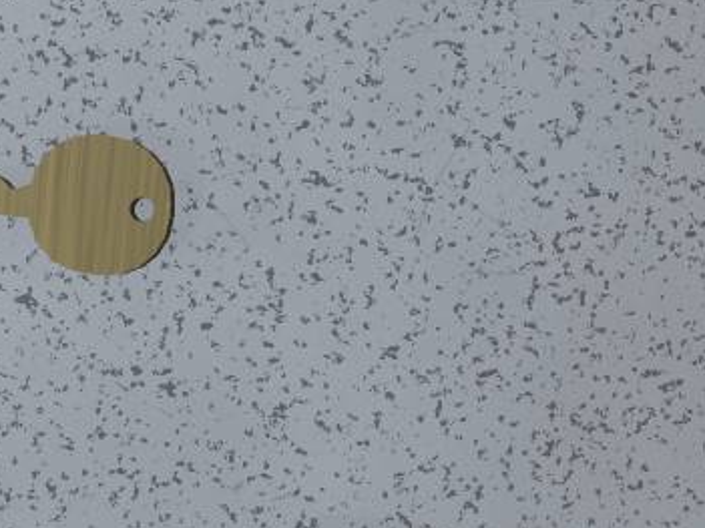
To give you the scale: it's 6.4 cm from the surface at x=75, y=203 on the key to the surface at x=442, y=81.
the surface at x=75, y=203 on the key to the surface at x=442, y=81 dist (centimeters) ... 6.4
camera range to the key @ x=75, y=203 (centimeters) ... 20.9
